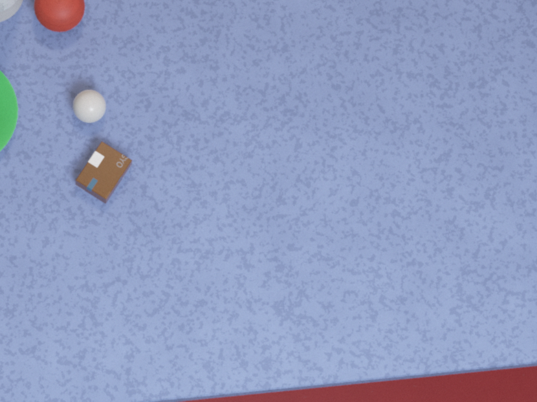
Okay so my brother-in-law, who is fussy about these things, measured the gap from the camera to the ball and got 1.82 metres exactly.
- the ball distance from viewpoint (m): 1.82
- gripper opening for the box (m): 0.04
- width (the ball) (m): 0.03
